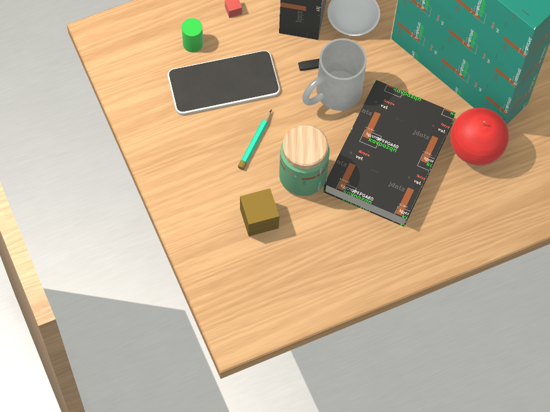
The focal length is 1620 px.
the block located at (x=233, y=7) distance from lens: 2.43 m
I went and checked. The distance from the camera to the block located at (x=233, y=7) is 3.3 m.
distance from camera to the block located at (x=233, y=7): 3.3 m
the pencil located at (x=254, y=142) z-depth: 3.2 m
